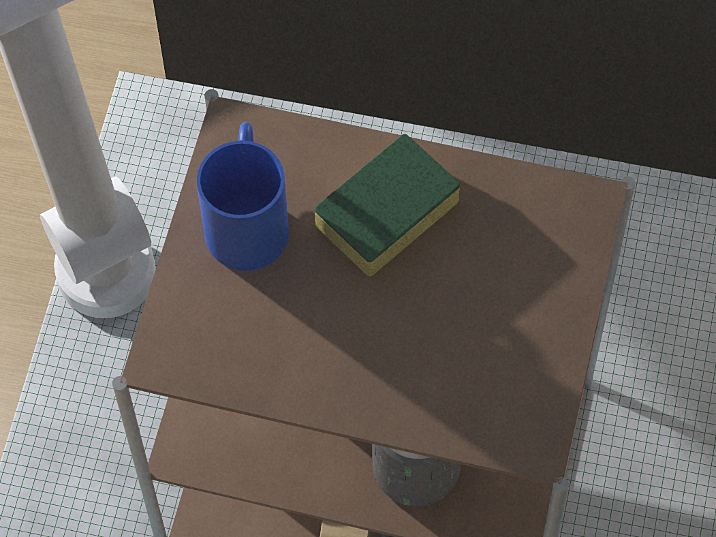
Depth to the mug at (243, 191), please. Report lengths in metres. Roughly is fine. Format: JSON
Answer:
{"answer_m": 1.9}
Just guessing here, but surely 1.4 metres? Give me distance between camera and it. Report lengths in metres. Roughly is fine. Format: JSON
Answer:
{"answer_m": 1.9}
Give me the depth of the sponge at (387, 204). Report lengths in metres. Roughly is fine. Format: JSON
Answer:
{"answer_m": 1.9}
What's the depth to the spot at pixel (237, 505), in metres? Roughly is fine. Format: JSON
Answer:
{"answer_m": 2.3}
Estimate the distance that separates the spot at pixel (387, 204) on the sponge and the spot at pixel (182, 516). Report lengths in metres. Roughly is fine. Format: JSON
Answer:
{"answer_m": 0.5}
